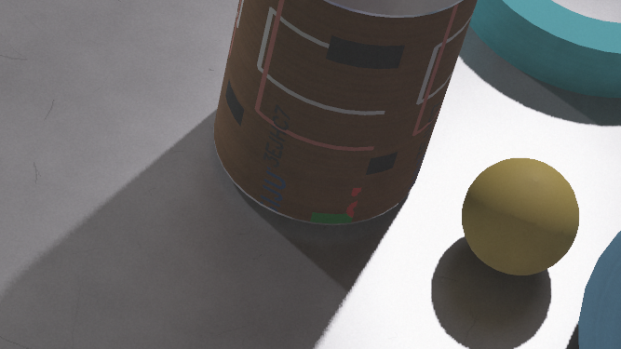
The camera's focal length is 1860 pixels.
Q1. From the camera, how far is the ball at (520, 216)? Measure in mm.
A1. Approx. 607 mm.

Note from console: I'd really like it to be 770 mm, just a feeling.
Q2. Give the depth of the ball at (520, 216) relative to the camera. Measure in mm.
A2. Approx. 607 mm.

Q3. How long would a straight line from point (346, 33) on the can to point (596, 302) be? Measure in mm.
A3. Approx. 130 mm.

